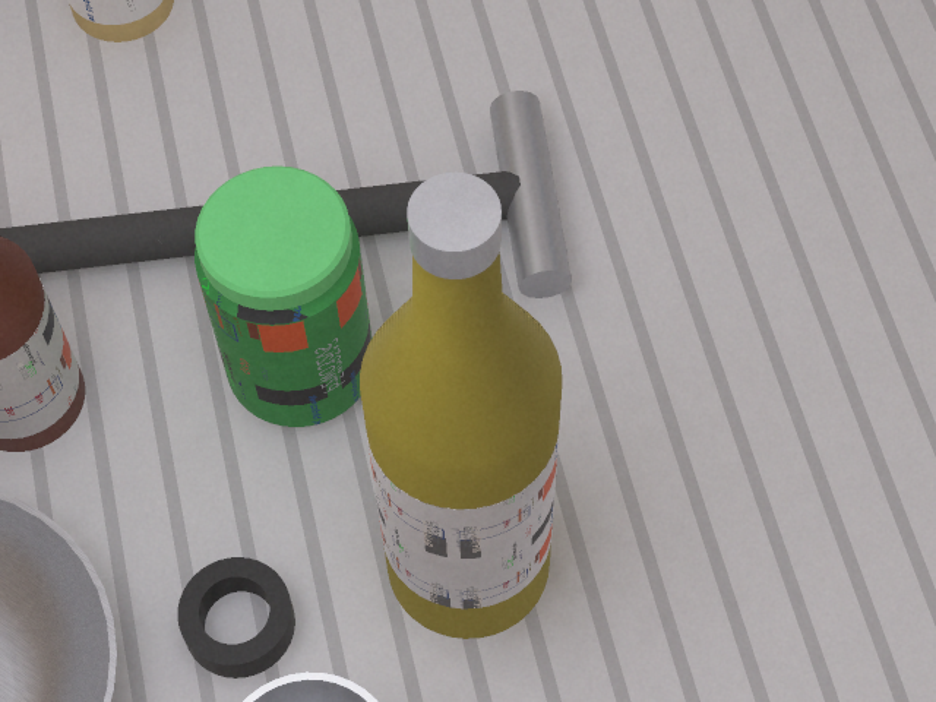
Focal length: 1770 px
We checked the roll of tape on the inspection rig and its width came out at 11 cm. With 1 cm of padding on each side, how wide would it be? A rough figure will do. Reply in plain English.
That comes to 13 cm.
